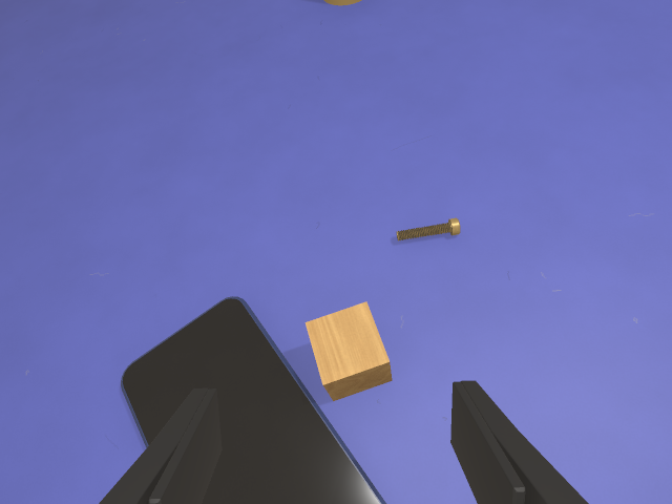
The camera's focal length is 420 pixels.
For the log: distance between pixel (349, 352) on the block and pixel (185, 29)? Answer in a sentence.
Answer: A string stretched from pixel (349, 352) on the block to pixel (185, 29) would measure 14.2 inches.
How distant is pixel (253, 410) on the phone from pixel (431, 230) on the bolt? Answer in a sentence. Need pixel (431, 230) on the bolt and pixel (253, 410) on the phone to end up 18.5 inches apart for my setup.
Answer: As the crow flies, pixel (431, 230) on the bolt to pixel (253, 410) on the phone is 5.1 inches.
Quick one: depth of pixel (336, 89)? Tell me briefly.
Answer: Pixel (336, 89) is at a depth of 12.5 inches.
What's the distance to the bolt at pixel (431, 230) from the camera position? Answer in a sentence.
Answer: The bolt at pixel (431, 230) has a depth from the camera of 9.2 inches.
